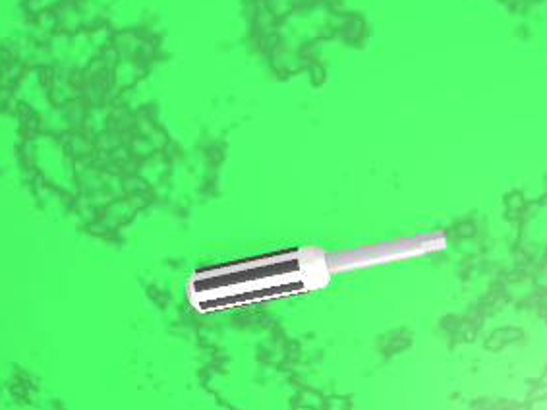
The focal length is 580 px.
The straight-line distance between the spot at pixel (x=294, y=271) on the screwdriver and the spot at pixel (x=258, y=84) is 7.6 cm.
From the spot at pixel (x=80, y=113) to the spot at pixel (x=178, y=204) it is 5.9 cm.
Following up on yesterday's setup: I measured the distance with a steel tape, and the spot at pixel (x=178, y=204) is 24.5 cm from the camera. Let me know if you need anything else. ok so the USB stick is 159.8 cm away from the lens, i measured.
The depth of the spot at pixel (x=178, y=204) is 24.5 cm.
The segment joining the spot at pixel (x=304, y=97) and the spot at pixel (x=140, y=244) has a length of 9.6 cm.
